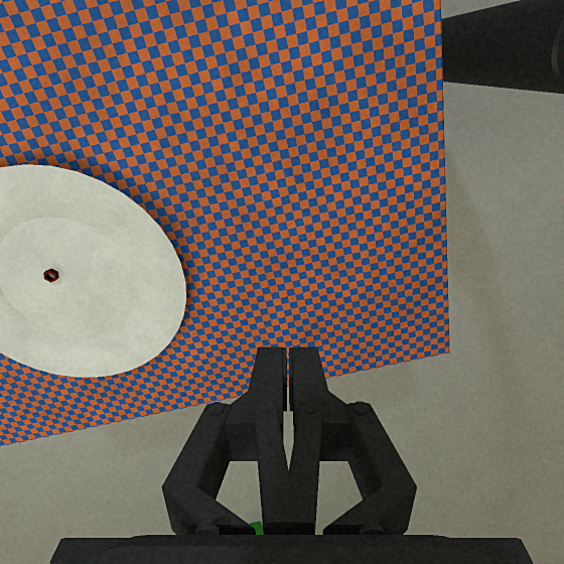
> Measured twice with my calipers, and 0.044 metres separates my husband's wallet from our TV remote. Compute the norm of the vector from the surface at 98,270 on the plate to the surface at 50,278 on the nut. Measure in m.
0.053 metres
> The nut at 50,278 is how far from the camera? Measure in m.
0.445 metres
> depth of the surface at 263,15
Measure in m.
0.344 metres
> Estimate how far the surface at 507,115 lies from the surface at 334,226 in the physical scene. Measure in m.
0.892 metres
